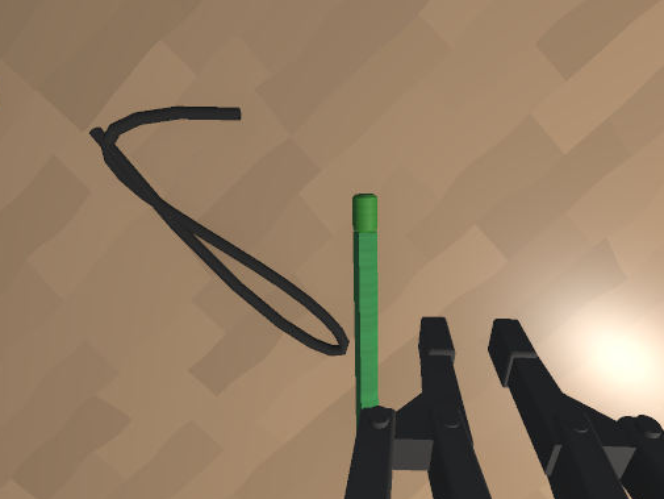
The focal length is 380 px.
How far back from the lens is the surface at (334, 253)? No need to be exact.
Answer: 14 cm.
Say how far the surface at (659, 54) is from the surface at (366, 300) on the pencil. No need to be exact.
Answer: 13 cm.
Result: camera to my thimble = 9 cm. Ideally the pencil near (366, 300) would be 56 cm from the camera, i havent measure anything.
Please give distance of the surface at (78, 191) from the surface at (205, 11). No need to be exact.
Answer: 8 cm.
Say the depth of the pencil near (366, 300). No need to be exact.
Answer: 13 cm.
